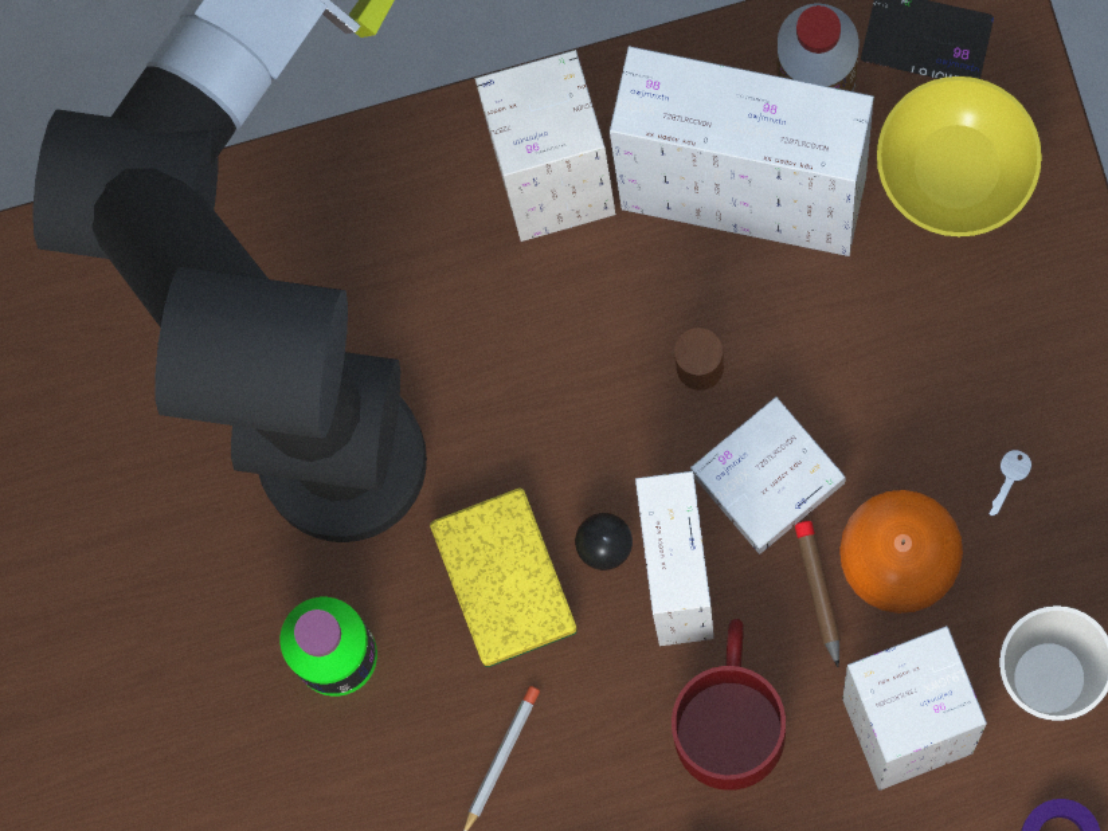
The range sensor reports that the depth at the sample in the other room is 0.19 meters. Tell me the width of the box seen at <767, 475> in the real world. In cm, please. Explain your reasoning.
Distance ≈ 289.8 cm
Edge pixels: (724, 511), (811, 438)
Span in the image = √((811 − 724)² + (511 − 438)²) = 114 px
Focal length ≈ 4190 px
Actual span = distance × span in the image / focal length = 289.8 × 114 / 4190 = 7.9 cm
